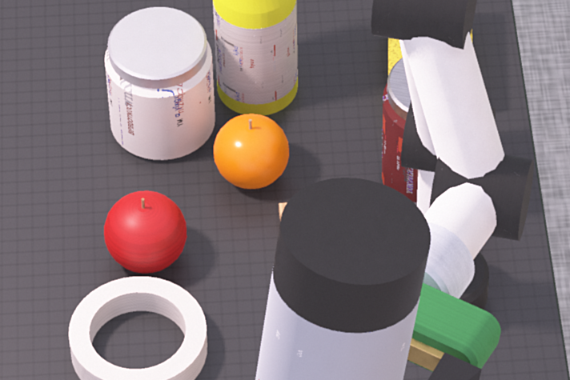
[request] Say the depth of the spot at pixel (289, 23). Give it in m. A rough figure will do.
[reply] 2.4
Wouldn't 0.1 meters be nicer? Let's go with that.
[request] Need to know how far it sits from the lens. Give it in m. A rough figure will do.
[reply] 2.4
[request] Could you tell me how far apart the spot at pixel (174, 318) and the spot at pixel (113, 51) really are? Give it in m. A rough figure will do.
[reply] 0.2
